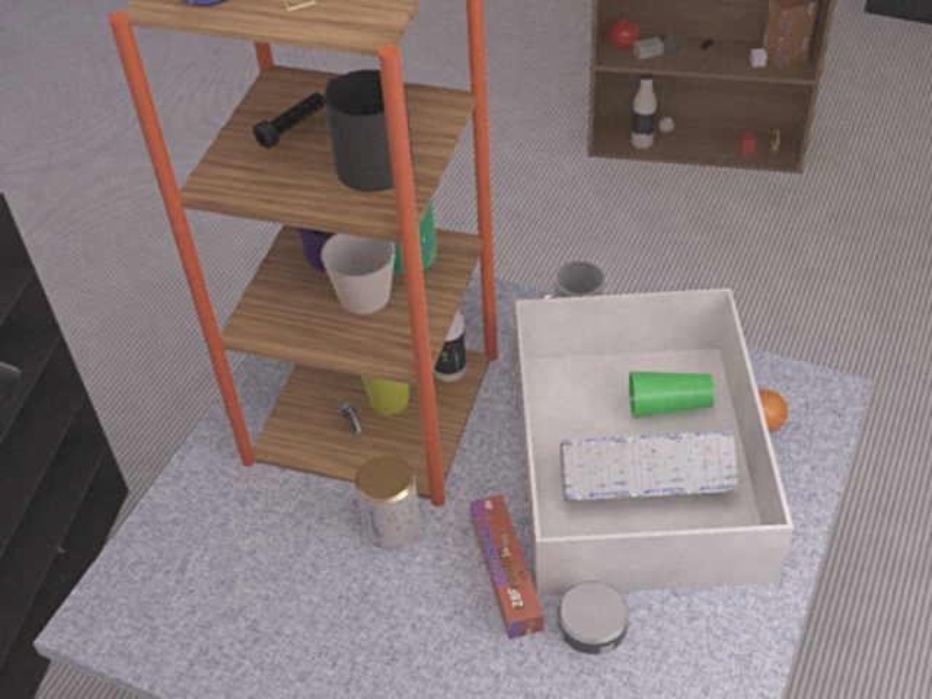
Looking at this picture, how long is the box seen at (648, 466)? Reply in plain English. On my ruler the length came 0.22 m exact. It's 0.22 m long.
